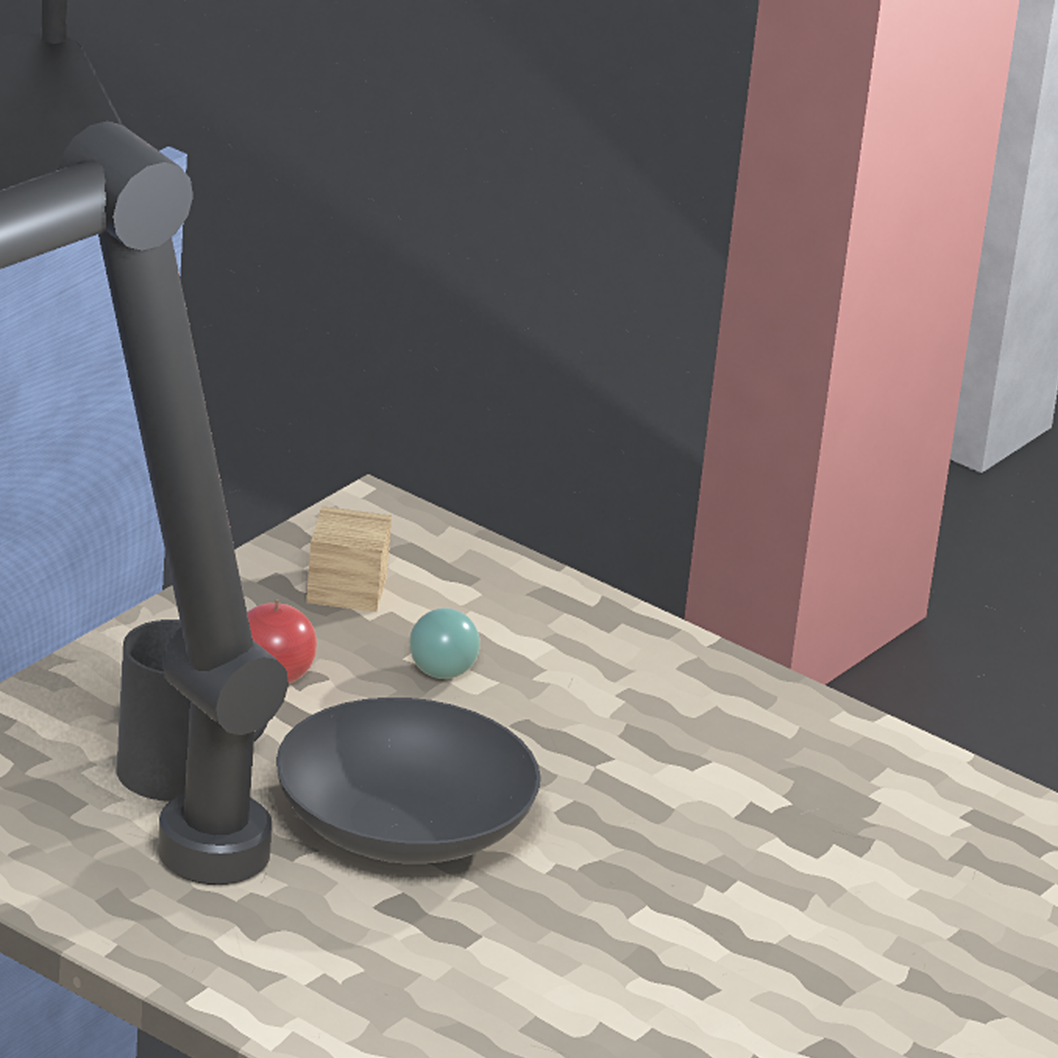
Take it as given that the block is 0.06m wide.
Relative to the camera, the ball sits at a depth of 3.83m.
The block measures 0.06m across.
